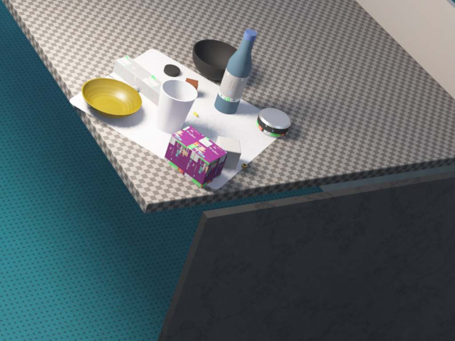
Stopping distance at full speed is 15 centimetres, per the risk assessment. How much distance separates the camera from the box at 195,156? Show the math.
Actual size ≈ 10.1 cm
Edge pixels: (182, 173), (208, 138)
Apparent size = √((208 − 182)² + (173 − 138)²) = 44 px
Focal length ≈ 1160 px
Depth = focal length × actual size / apparent size = 1160 × 10.1 / 44 = 266.3 cm
